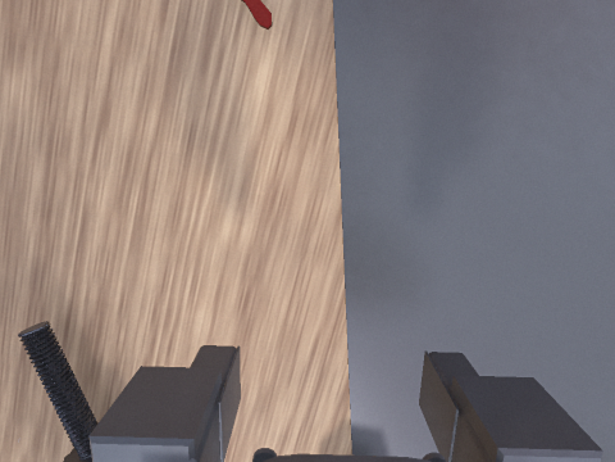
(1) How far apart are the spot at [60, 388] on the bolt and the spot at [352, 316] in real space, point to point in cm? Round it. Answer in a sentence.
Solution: The direct distance between the spot at [60, 388] on the bolt and the spot at [352, 316] works out to 13 cm.
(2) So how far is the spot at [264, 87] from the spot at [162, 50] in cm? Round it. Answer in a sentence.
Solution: A straight line from the spot at [264, 87] to the spot at [162, 50] would be 4 cm long.
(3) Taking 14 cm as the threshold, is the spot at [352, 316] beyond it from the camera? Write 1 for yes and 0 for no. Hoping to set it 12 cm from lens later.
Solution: 1
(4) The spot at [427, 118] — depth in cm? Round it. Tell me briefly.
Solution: The spot at [427, 118] sits 15 cm from the camera.
